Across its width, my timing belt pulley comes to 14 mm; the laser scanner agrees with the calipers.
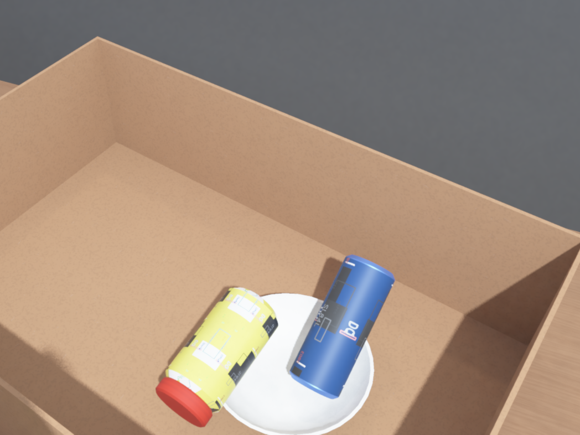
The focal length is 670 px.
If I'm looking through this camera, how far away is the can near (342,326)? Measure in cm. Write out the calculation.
True size ≈ 5.2 cm
Opposite edges: (317, 314), (366, 338)
Size in pixels = √((366 − 317)² + (338 − 314)²) = 55 px
Distance = focal length × true size ÷ size in pixels = 670 × 5.2 ÷ 55 = 63.3 cm
